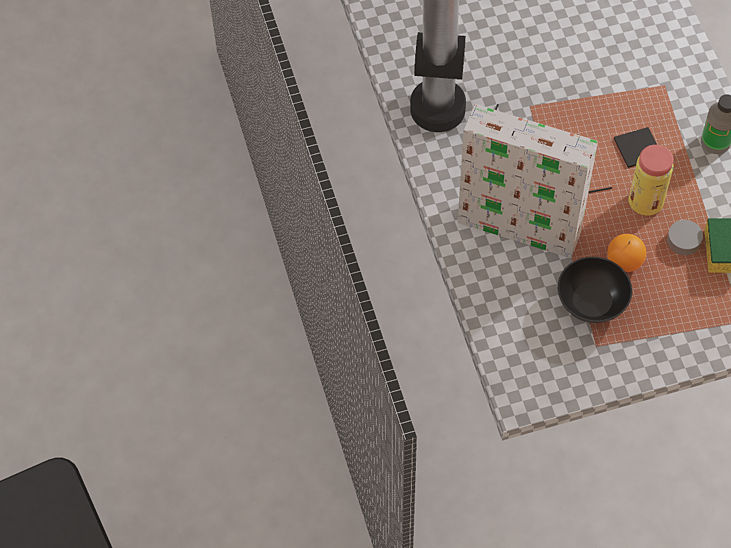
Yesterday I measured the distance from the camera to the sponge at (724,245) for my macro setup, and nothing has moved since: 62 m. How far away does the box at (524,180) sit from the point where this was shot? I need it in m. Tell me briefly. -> Roughly 2.75 m from the viewpoint.
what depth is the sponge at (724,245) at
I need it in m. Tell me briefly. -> That 62 m doesn't fit this picture. I'd estimate 2.87 m.
